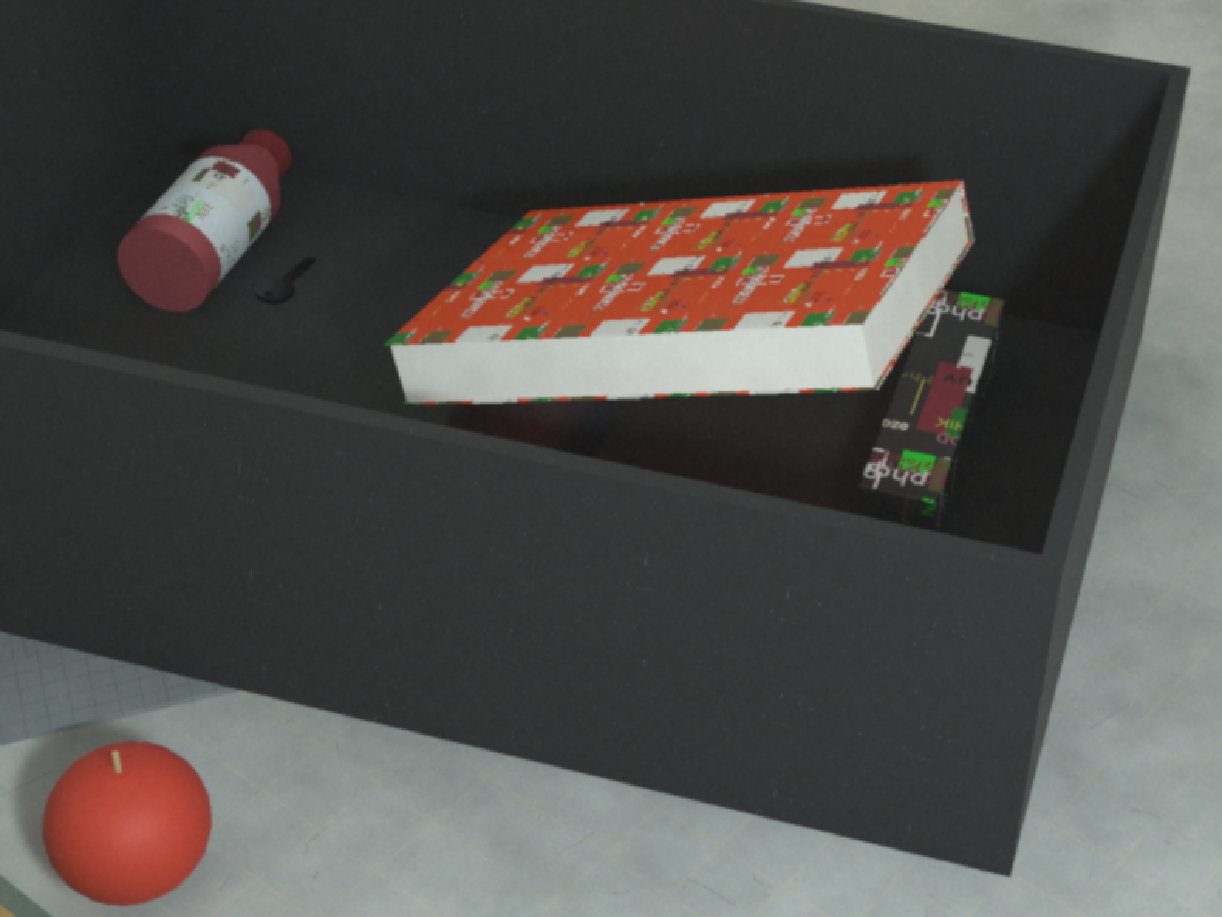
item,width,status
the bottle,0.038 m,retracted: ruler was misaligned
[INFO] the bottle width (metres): 0.051
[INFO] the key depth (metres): 1.232
